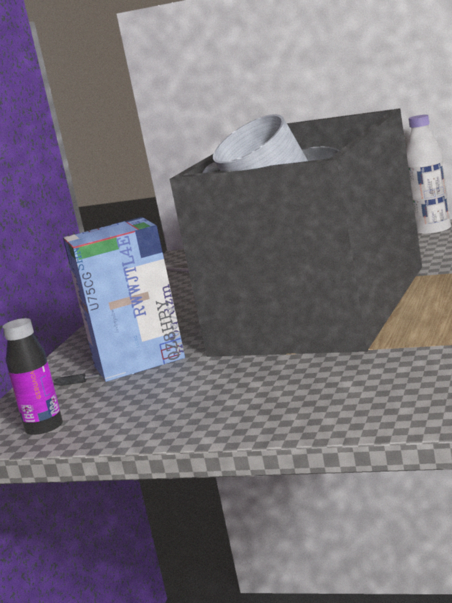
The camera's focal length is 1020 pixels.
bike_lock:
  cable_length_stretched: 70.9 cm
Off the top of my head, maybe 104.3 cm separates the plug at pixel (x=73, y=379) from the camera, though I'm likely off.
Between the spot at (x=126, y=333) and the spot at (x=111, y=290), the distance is 5.6 cm.
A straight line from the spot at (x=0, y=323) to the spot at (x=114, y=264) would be 42.6 cm long.
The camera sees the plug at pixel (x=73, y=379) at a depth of 121.6 cm.
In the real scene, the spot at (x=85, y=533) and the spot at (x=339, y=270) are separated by 83.7 cm, point to point.
